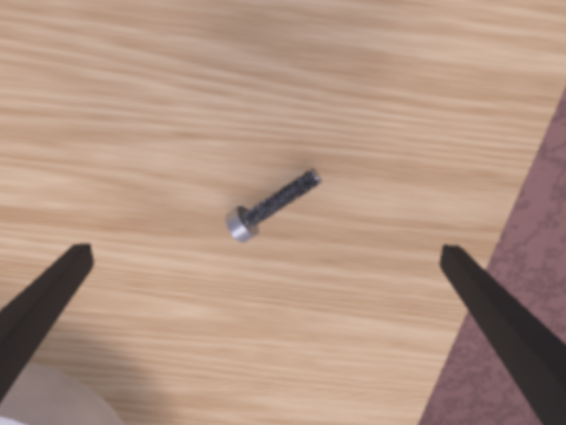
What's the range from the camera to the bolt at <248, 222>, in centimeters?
15.9 cm

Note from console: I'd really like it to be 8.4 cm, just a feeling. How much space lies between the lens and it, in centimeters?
15.9 cm

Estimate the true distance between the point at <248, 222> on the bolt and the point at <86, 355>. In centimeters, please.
13.6 cm

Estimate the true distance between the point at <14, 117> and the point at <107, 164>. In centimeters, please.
4.1 cm

